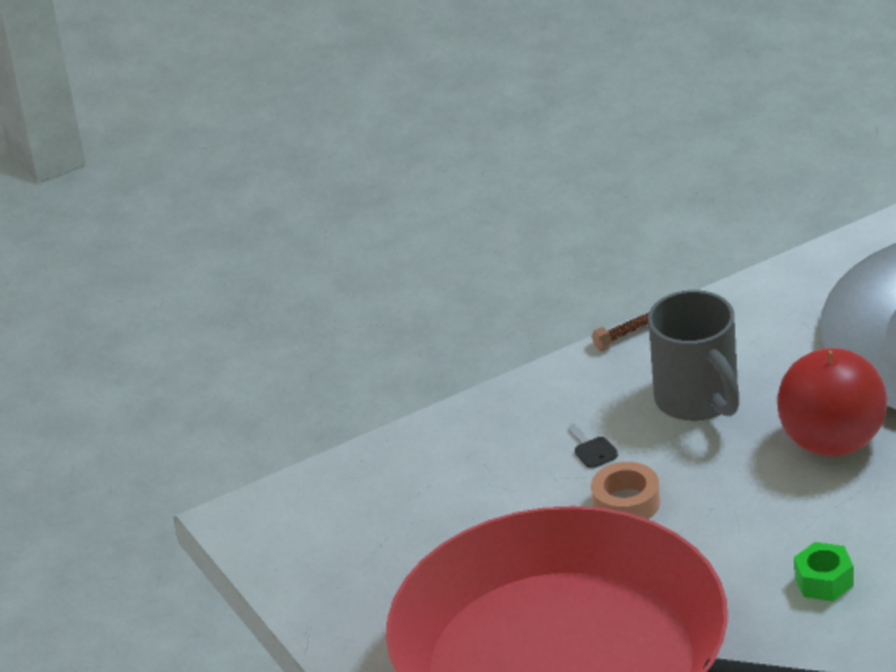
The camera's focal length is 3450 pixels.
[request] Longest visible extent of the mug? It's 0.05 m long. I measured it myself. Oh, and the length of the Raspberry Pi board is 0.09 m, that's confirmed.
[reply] 0.05 m
